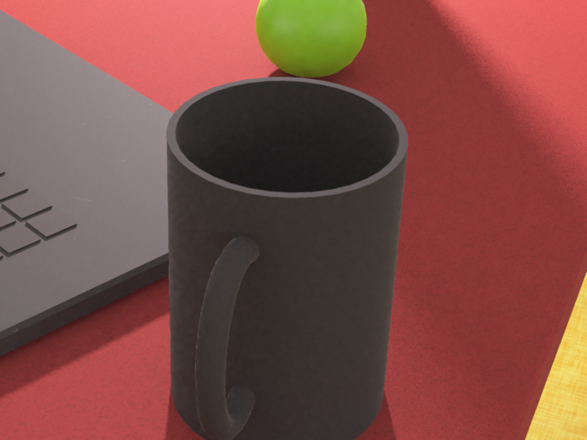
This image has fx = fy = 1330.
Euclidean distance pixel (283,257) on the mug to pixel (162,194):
18.4 cm
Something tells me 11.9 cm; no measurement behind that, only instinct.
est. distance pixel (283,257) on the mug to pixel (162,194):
18.4 cm
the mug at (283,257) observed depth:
43.8 cm
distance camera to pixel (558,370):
149.6 cm
